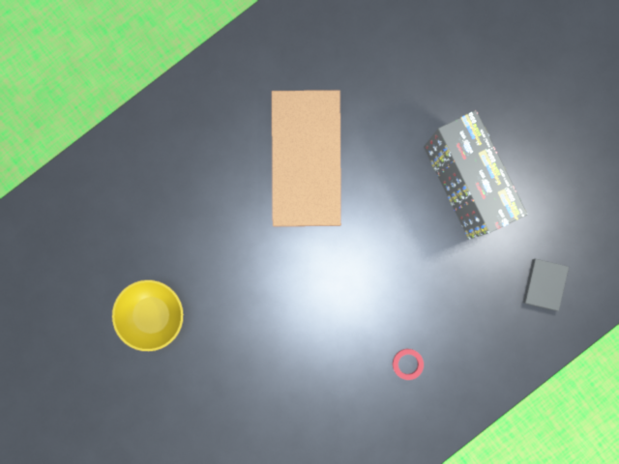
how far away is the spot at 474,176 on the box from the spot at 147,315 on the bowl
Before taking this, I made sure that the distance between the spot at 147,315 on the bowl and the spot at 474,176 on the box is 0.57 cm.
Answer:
That 0.57 cm doesn't fit this picture. I'd estimate 0.57 m.
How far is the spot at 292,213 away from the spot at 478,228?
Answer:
0.3 m
